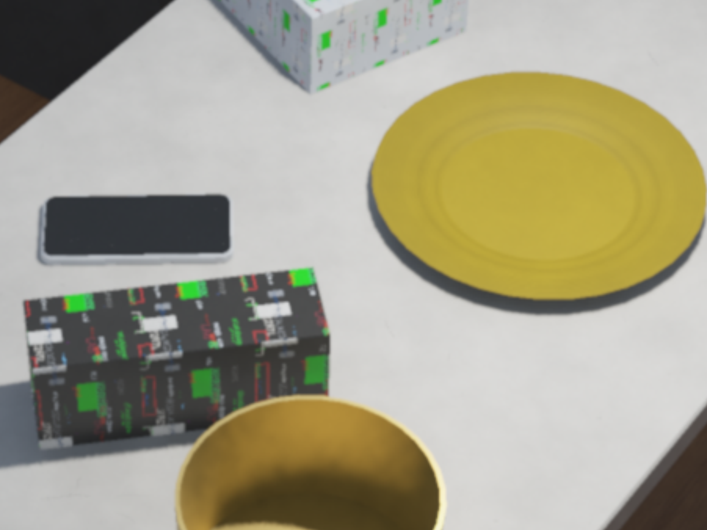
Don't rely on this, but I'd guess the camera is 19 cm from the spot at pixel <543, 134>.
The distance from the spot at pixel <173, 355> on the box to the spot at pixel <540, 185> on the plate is 37 cm.
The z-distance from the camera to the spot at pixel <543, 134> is 195 cm.
